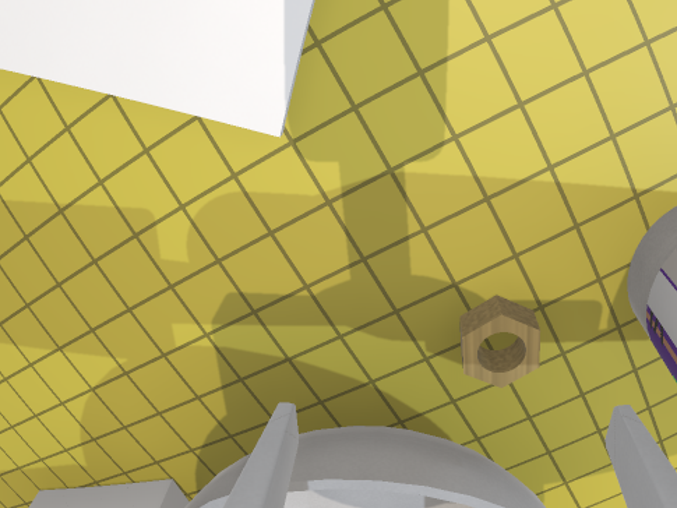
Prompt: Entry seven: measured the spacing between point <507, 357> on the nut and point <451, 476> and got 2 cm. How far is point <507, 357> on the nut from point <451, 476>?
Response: 2 cm

